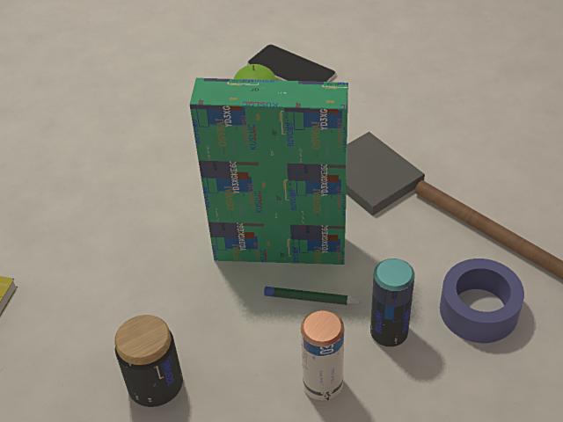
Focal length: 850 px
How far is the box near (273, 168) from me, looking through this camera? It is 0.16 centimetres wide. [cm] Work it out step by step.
0.16 centimetres can't be right, so I'll go by the picture.
Physical span ≈ 19.5 cm
Opposite edges: (199, 169), (346, 172)
Span in pixels = √((346 - 199)² + (172 - 169)²) = 147 px
Distance = focal length · physical span / span in pixels = 850 · 19.5 / 147 = 112.8 cm
